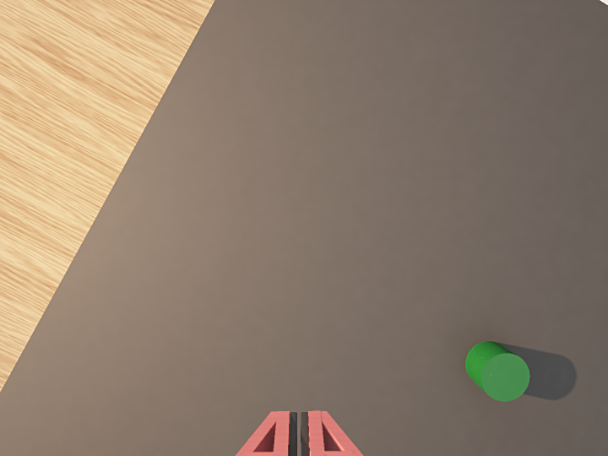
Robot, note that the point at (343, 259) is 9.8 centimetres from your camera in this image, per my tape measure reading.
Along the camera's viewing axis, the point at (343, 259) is 9.8 centimetres out.
